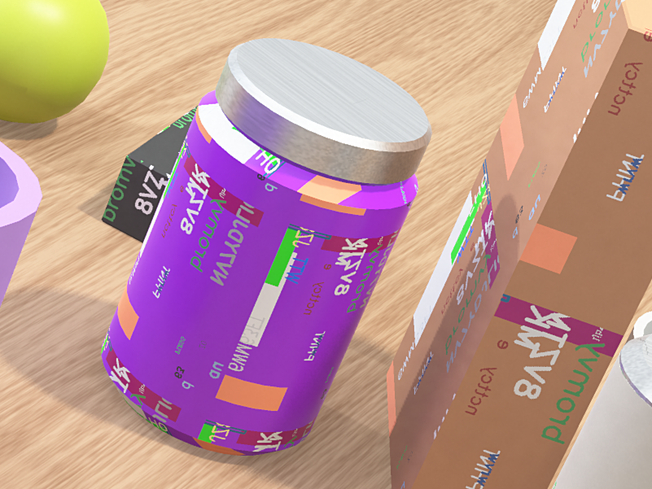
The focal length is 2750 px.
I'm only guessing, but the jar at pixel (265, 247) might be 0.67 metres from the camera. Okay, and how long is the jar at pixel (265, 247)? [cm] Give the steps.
Distance ≈ 84.0 cm
Endpoints: (179, 438), (348, 58)
Span in the image = sqrt((348 - 179)^2 + (438 - 58)^2) = 416 px
Physical span = distance * span in the image / focal length = 84.0 * 416 / 2750 = 12.7 cm
